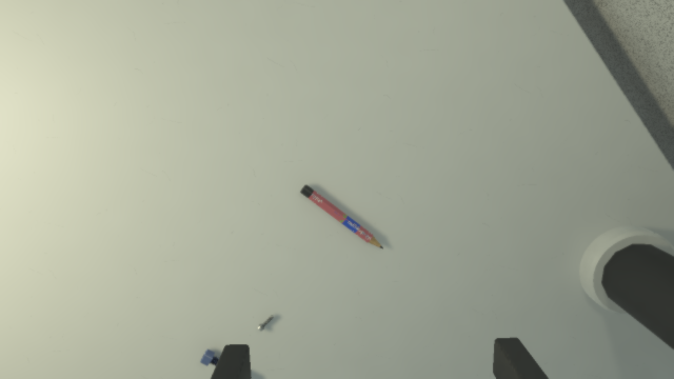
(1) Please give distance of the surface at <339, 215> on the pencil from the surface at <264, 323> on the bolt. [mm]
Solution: They're about 143 millimetres apart.
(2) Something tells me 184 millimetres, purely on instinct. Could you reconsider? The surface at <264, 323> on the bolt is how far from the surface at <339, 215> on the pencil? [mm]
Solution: Just about 143 millimetres.
